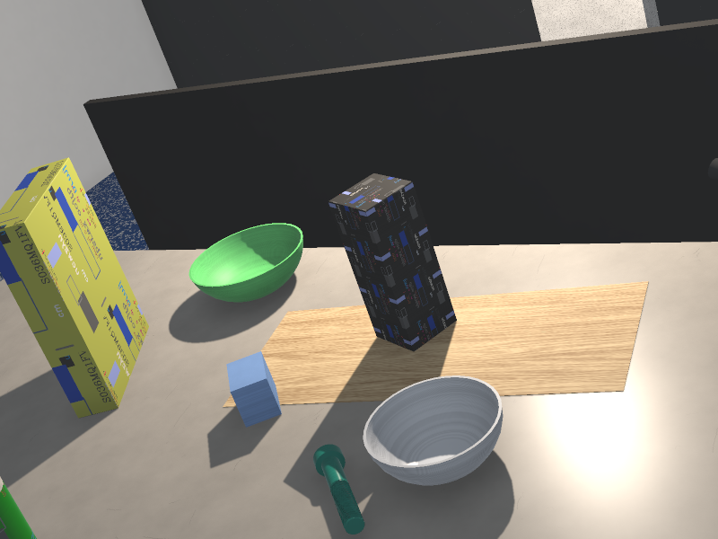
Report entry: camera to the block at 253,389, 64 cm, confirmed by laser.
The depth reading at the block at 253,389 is 64 cm.
